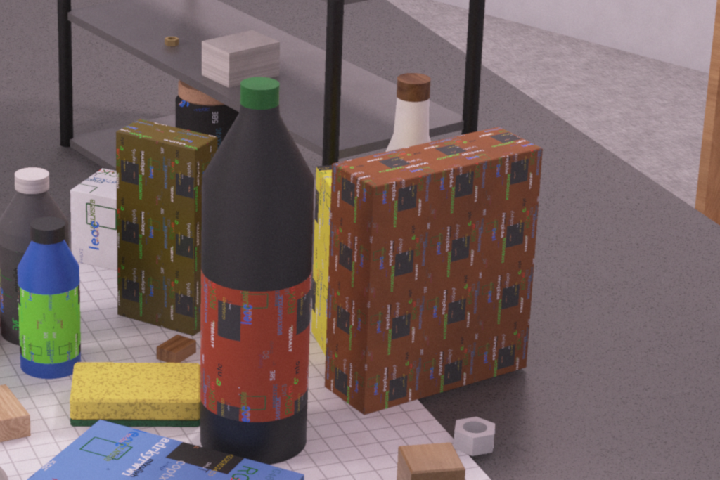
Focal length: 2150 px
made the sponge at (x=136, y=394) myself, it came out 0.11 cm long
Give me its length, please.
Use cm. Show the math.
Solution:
0.11 cm can't be right, so I'll go by the picture.
Distance from the camera ≈ 178.8 cm
Edge pixels: (70, 394), (200, 395)
Size in the image = √((200 − 70)² + (395 − 394)²) = 130 px
Actual size = distance from the camera × size in the image ÷ focal length = 178.8 × 130 ÷ 2150 = 10.8 cm
